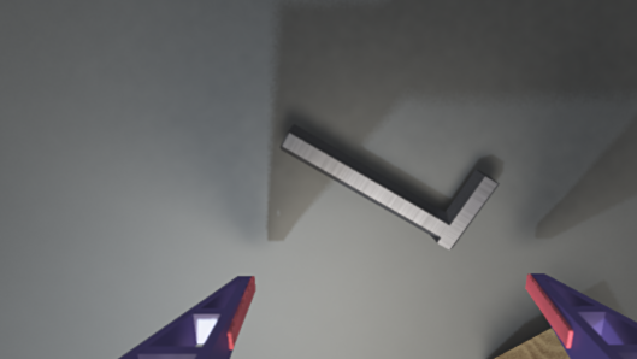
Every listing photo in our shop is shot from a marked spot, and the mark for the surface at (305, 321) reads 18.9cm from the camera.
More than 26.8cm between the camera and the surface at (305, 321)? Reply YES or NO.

NO

